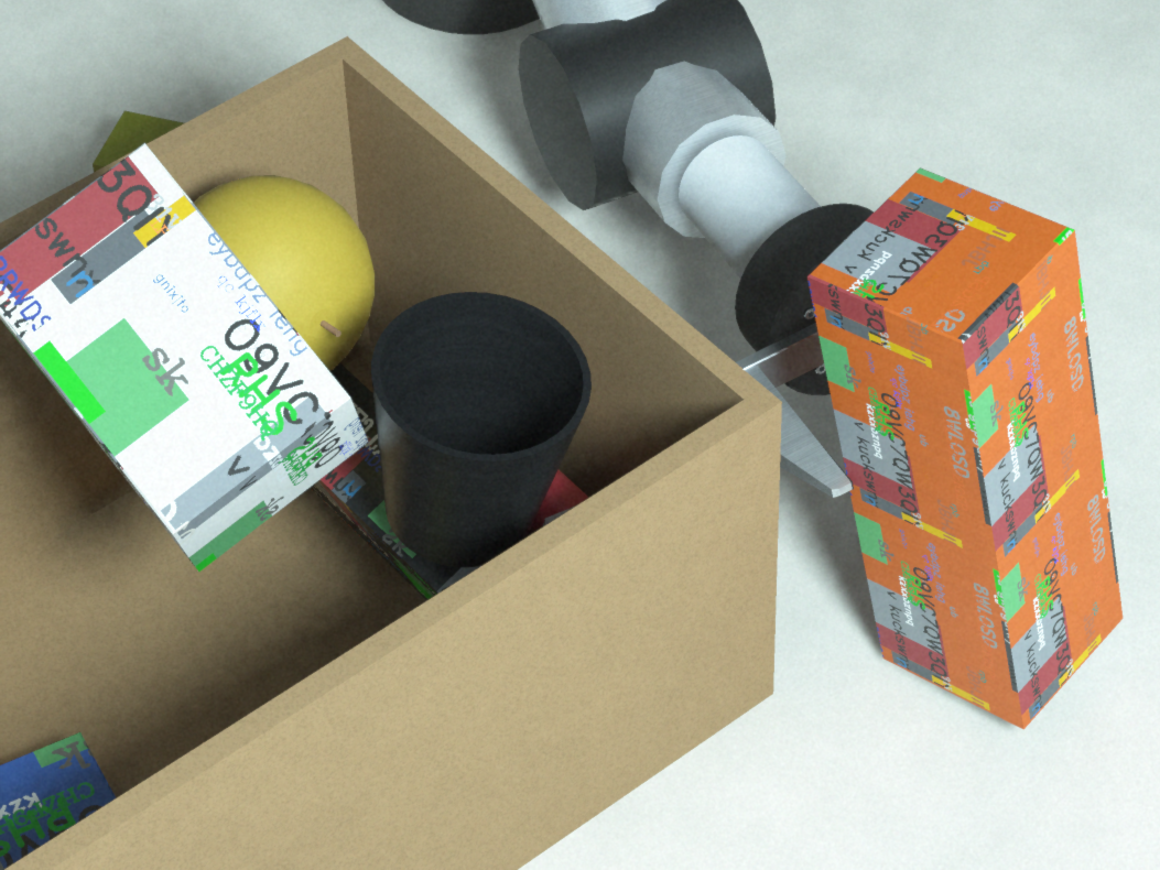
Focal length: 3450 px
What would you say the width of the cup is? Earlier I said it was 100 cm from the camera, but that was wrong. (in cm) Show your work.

Depth ≈ 122.9 cm
Edges: (372, 382), (558, 469)
Size in the image = √((558 − 372)² + (469 − 382)²) = 205 px
Real size = depth × size in the image ÷ focal length = 122.9 × 205 ÷ 3450 = 7.3 cm
